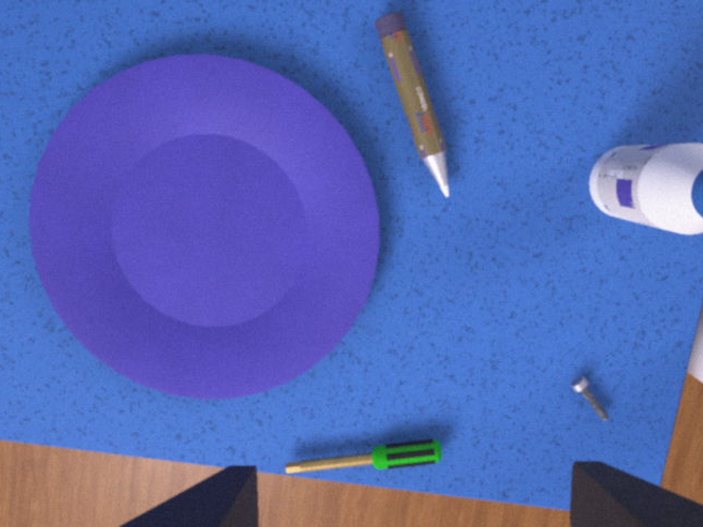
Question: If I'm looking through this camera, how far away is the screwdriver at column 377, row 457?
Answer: Around 17.5 inches.

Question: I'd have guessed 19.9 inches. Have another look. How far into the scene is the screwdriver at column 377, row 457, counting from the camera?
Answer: Around 17.5 inches.

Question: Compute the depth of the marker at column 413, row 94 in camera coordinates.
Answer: Around 15.8 inches.

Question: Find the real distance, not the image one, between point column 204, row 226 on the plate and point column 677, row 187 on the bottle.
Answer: Around 11.3 inches.

